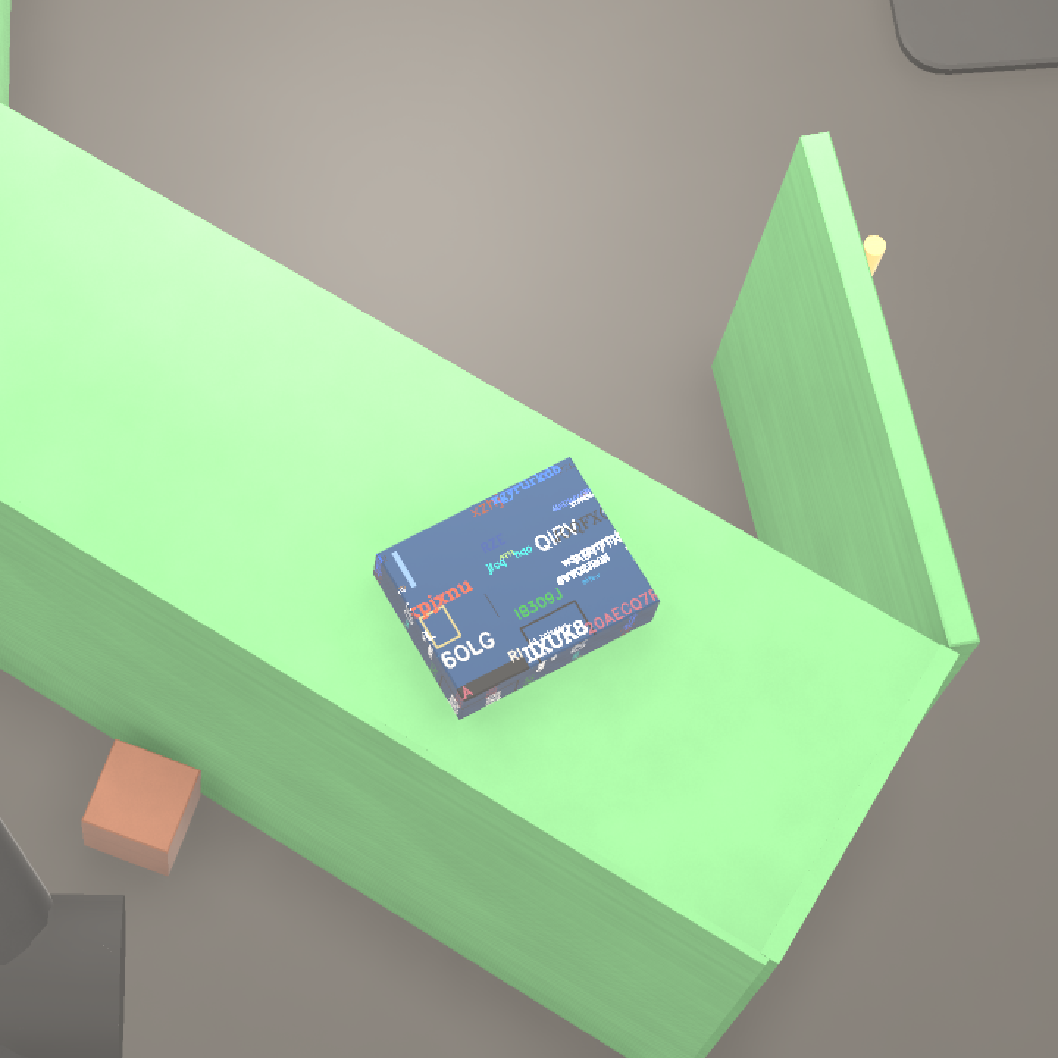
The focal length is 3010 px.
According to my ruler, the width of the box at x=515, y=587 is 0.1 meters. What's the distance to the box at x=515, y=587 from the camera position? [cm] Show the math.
True span ≈ 10.0 cm (as stated)
Opposite edges: (412, 640), (617, 534)
Span in the image = √((617 - 412)² + (640 - 534)²) = 231 px
Distance = focal length × true span / span in the image = 3010 × 10.0 / 231 = 130.3 cm
